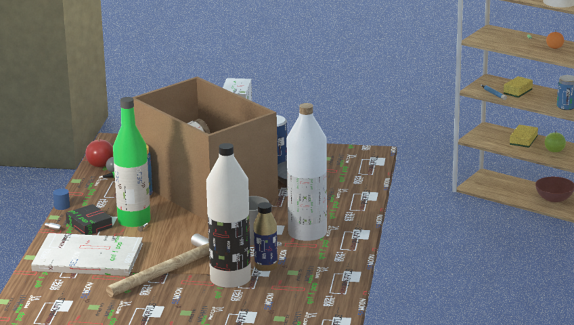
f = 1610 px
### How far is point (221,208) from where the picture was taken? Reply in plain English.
It's 3.36 meters away.

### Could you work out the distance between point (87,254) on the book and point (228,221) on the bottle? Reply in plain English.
About 0.37 meters.

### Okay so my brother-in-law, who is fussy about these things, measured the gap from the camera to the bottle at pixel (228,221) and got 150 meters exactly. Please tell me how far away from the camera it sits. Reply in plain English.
That 150 meters doesn't fit this picture. I'd estimate 3.37 meters.

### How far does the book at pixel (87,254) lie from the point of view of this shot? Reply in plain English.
Close to 3.54 meters.

